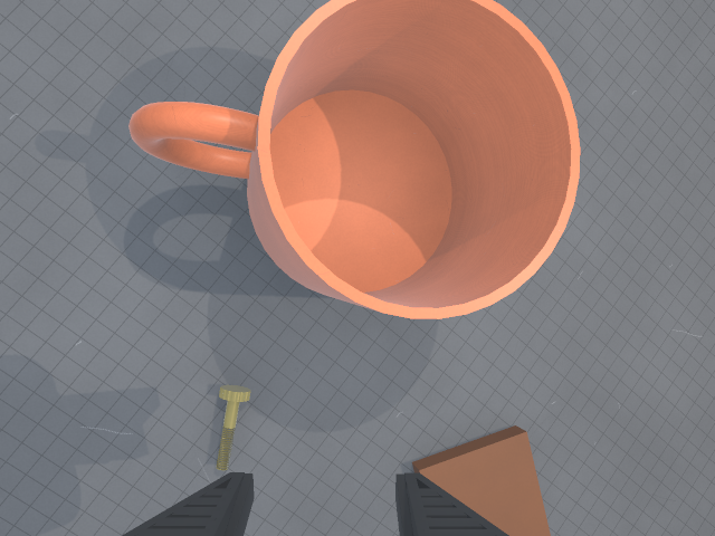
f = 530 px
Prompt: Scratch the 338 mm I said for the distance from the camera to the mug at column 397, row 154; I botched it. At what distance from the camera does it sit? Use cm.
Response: ~22.8 centimeters.

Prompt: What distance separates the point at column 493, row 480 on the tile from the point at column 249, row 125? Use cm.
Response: ~18.3 centimeters.

